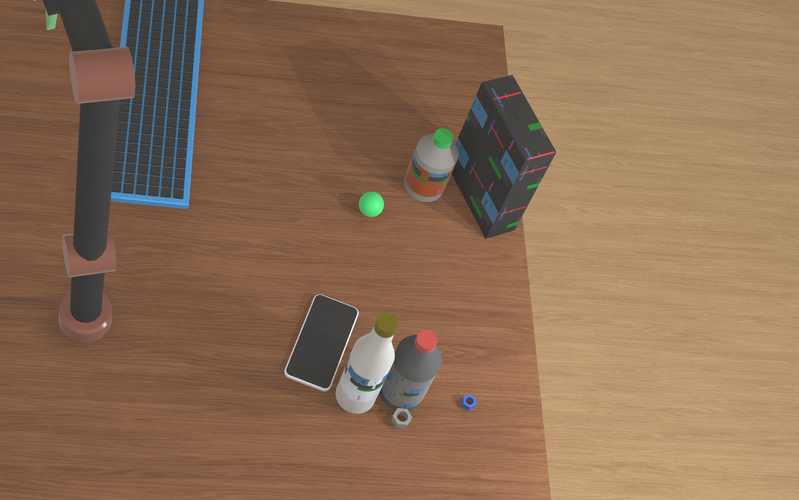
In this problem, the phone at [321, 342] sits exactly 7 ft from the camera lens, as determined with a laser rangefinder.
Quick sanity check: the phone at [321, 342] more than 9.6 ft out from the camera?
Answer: No
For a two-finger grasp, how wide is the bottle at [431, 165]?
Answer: Approximately 0.2 ft
